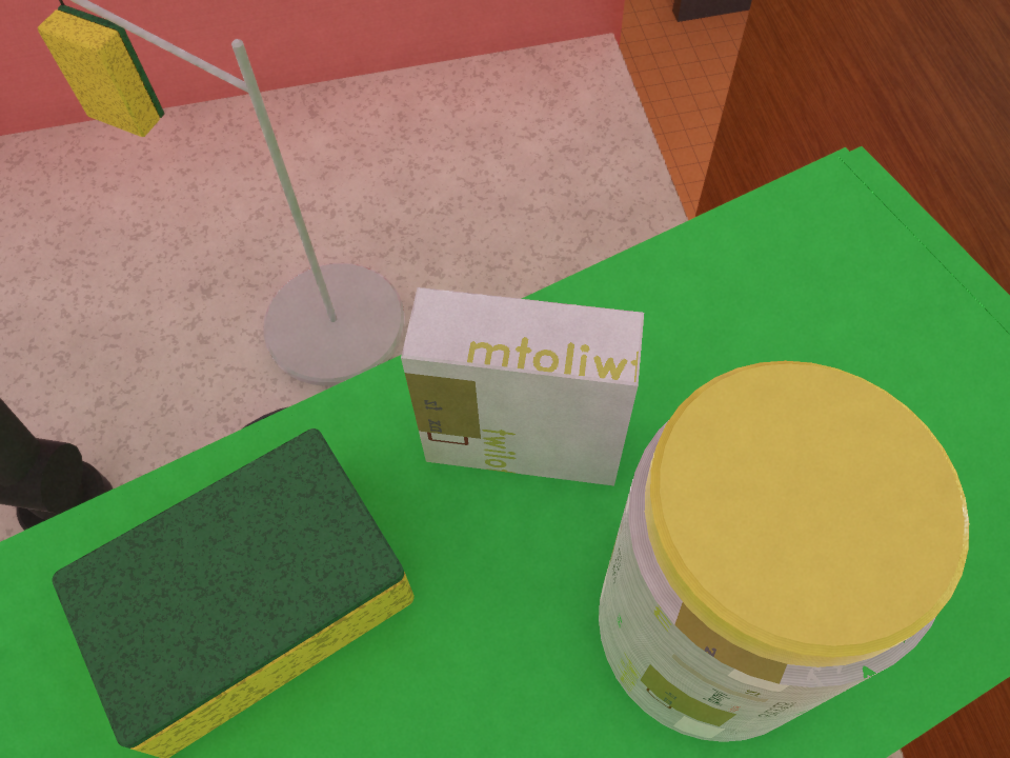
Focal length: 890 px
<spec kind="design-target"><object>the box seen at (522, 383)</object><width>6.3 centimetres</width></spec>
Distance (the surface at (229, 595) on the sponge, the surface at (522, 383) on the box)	11.9 centimetres
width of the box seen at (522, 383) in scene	7.4 centimetres
